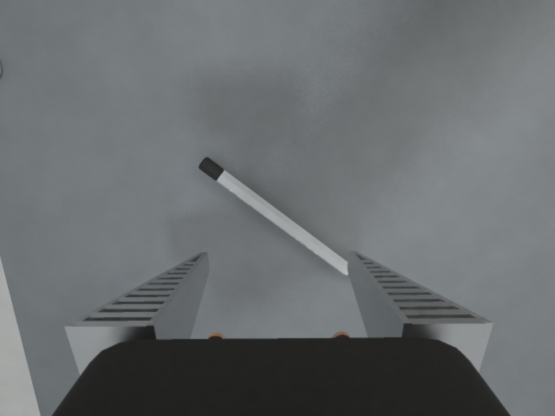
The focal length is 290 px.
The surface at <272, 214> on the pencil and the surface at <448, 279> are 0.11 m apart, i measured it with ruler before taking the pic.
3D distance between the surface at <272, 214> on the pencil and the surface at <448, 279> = 0.11 m
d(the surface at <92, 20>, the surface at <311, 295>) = 0.18 m
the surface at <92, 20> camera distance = 0.13 m
